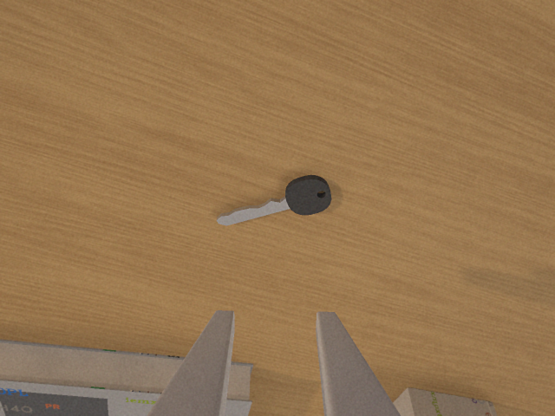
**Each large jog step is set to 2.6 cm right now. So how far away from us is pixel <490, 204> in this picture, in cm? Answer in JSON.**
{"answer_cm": 21.6}

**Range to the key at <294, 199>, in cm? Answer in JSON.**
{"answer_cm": 20.9}

